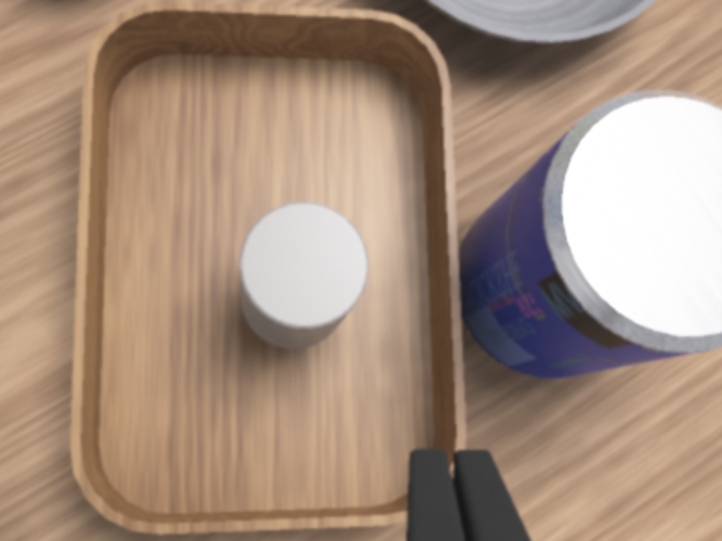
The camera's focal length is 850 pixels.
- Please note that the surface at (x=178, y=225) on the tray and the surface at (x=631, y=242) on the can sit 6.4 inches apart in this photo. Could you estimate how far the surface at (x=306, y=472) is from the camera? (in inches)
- ~11.7 inches.
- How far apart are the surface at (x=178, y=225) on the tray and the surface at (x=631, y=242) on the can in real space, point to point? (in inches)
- 6.4 inches.
